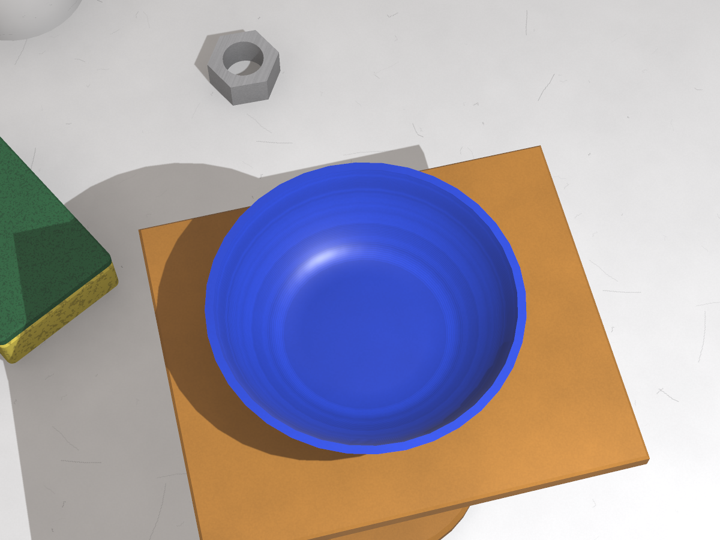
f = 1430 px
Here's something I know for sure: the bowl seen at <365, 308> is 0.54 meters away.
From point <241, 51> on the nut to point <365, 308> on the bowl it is 0.26 meters.
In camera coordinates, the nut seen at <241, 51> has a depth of 0.756 meters.
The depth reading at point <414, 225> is 0.543 meters.
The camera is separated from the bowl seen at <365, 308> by 0.54 meters.
